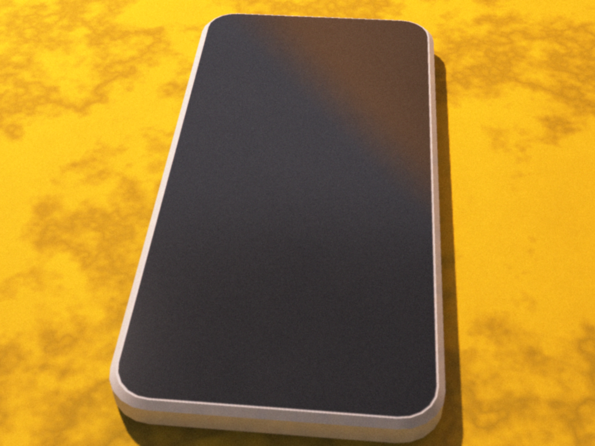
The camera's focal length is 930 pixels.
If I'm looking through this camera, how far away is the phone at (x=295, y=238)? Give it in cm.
21.5
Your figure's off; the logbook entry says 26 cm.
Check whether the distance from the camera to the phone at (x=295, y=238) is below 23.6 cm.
No.
